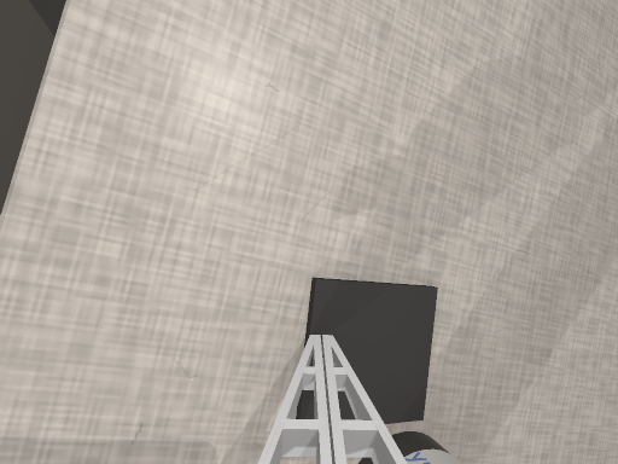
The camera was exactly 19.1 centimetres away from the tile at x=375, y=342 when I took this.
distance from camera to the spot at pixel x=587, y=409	27.1 centimetres
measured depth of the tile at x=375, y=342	19.1 centimetres
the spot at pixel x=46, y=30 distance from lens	84.8 centimetres
